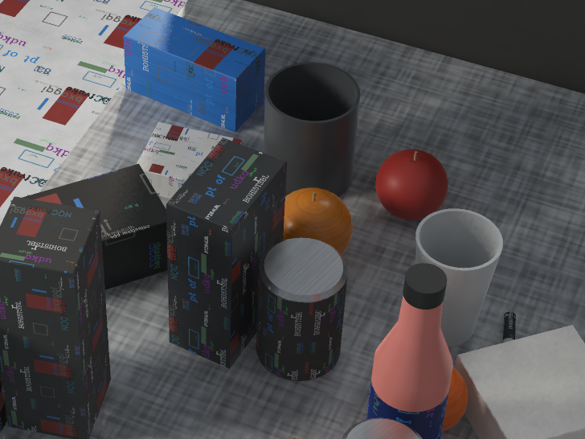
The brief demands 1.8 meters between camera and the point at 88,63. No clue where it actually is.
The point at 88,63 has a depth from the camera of 3.02 meters.
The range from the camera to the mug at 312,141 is 1.42 meters.
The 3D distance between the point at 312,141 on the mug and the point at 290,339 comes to 0.23 meters.
